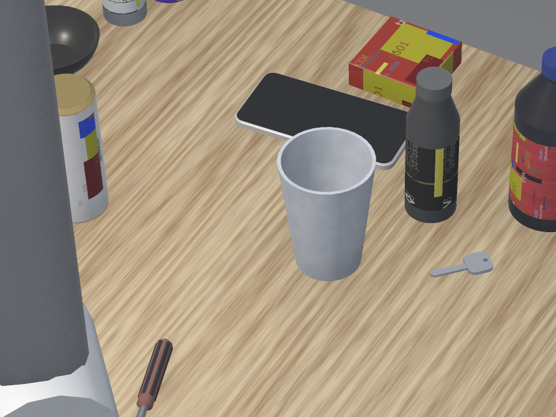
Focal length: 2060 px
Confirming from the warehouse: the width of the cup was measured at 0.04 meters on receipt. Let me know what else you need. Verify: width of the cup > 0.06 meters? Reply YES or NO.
NO
